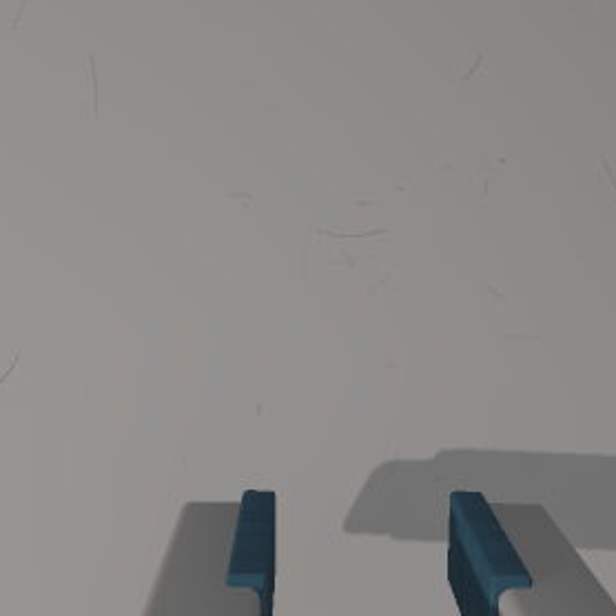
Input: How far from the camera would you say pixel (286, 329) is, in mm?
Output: 164 millimetres
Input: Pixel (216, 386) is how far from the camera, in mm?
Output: 159 millimetres
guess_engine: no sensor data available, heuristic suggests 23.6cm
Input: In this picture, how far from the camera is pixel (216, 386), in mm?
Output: 159 millimetres
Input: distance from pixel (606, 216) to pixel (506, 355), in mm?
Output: 41 millimetres
